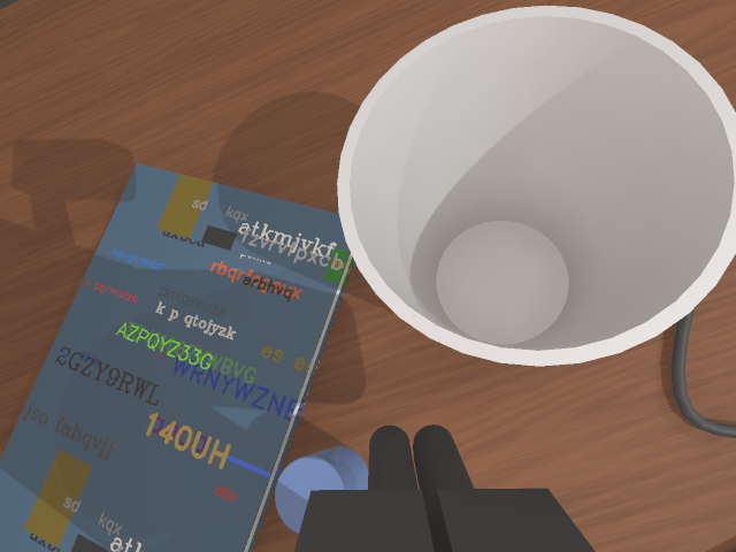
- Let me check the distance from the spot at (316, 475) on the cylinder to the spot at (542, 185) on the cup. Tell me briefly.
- Around 127 mm, point to point.
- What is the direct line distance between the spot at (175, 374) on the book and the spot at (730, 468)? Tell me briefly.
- Roughly 217 mm in a straight line.
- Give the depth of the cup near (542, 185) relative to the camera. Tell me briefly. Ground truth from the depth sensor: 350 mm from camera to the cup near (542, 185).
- 350 mm, going by the figure you gave.
